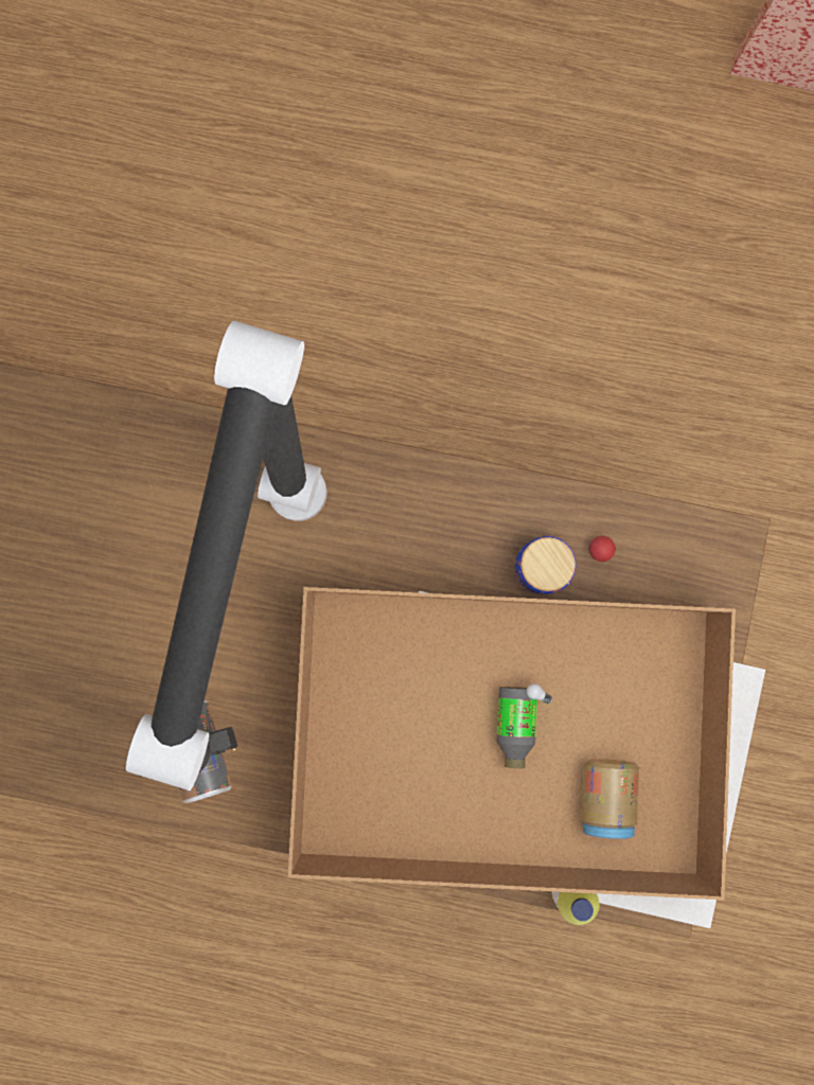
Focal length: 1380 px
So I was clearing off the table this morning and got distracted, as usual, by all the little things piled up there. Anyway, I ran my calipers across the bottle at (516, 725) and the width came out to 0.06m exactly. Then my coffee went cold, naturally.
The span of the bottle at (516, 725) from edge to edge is 0.06m.
